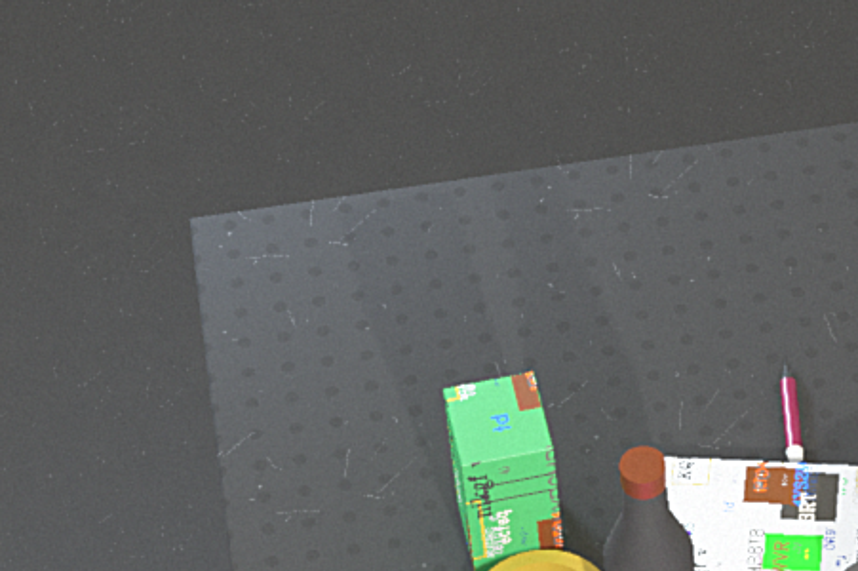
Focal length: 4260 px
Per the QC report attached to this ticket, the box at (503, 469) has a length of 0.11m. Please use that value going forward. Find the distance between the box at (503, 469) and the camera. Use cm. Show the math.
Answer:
Actual size ≈ 11.0 cm (given)
Edge pixels: (487, 380), (520, 552)
Size in the image = √((520 - 487)² + (552 - 380)²) = 175 px
Depth = focal length · actual size / size in the image = 4260 · 11.0 / 175 = 267.8 cm
